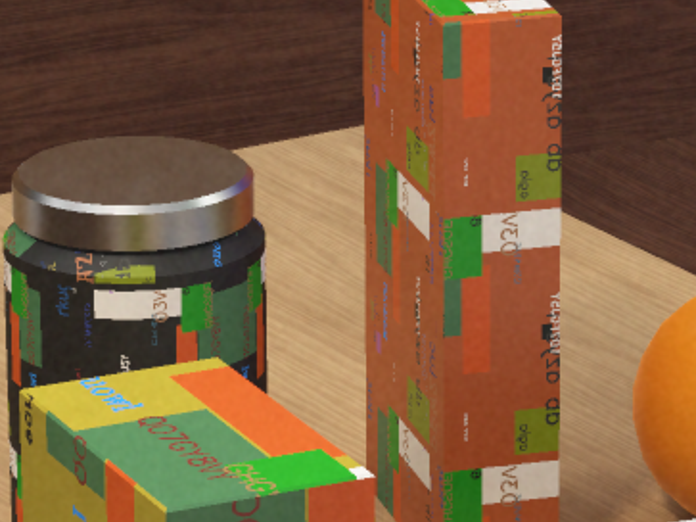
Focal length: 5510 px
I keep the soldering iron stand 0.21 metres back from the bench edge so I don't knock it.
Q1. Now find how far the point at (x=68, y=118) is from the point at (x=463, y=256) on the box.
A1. roughly 3.08 metres

